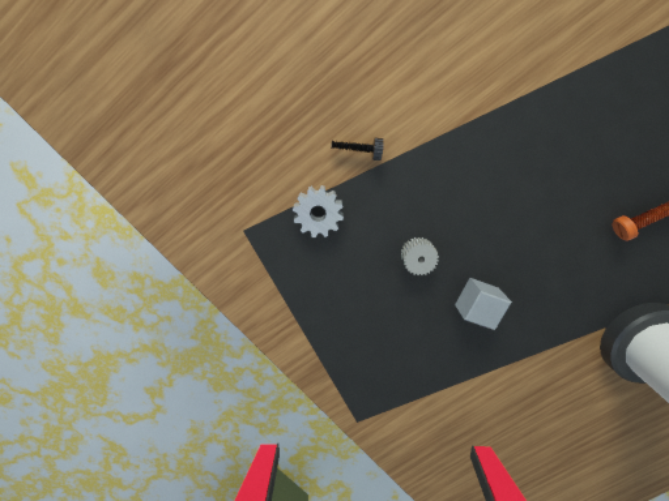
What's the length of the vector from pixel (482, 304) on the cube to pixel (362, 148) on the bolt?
18.5cm
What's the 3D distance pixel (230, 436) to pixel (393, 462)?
116cm
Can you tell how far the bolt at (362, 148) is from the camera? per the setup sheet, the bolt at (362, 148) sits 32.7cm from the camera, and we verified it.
32.7cm
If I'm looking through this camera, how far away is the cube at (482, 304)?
35.6cm
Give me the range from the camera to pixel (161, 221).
36cm
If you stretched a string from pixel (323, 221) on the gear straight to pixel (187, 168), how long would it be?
12.9cm
